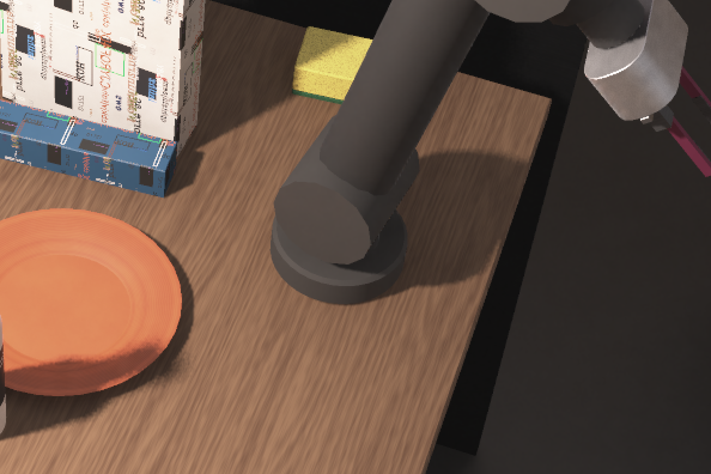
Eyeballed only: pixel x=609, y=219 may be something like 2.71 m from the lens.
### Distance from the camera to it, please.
Looks like 3.31 m.

